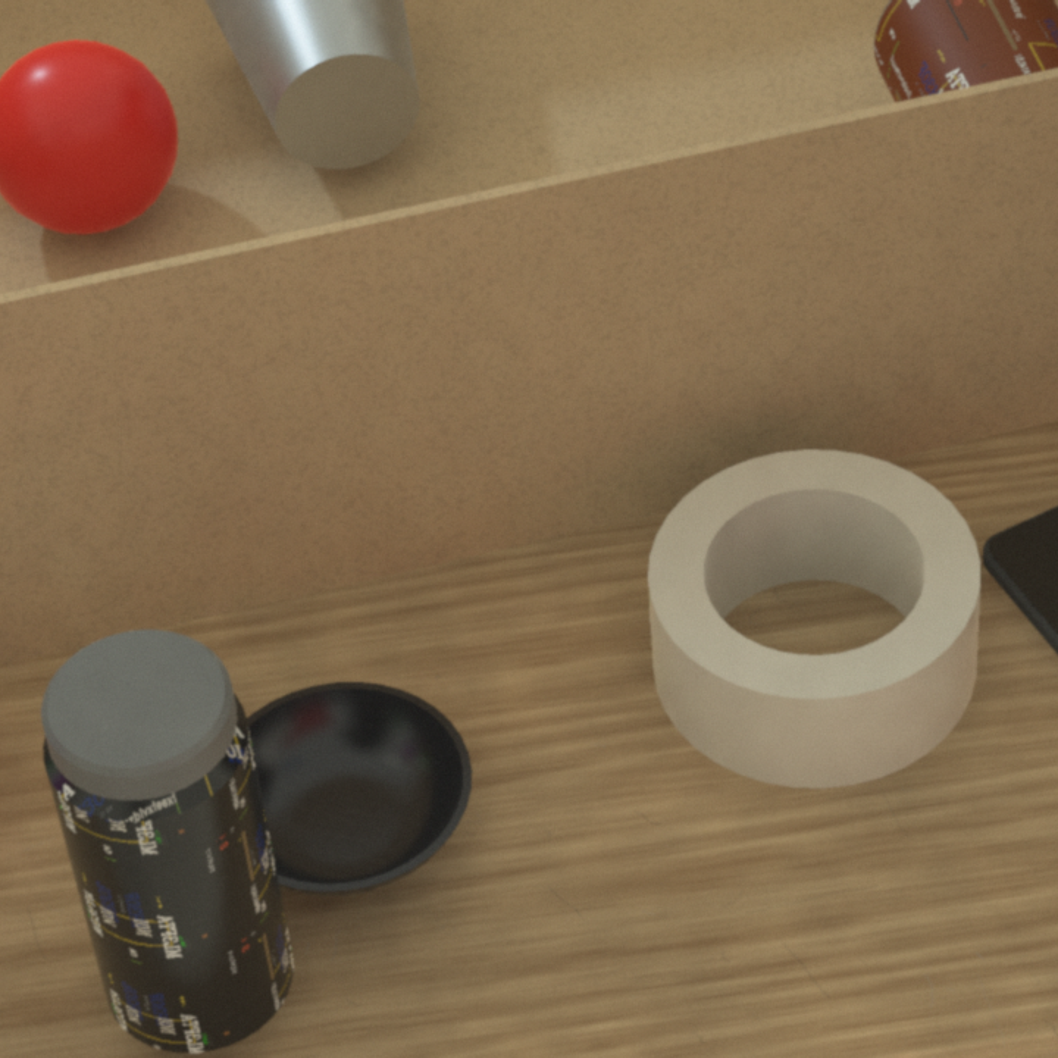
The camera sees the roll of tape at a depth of 1.27 m.
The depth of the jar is 1.07 m.
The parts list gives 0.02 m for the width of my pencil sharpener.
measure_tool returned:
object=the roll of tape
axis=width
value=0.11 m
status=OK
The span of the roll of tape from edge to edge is 0.11 m.
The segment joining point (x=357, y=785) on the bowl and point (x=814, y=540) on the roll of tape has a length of 0.18 m.
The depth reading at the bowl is 1.22 m.
